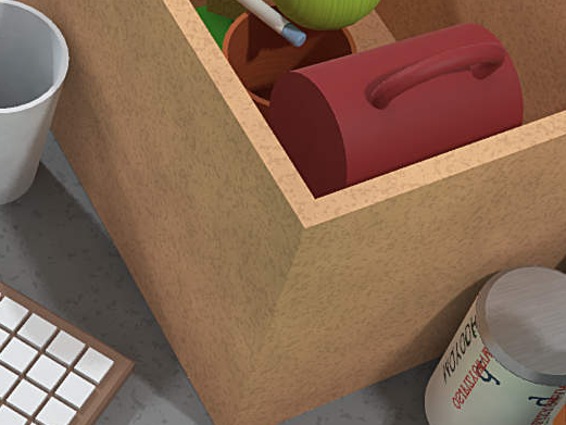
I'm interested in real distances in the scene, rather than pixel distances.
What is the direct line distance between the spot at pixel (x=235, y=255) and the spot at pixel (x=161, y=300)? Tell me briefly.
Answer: 12.9 cm or so.
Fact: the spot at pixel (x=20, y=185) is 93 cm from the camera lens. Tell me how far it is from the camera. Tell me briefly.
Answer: 93 cm from the camera.
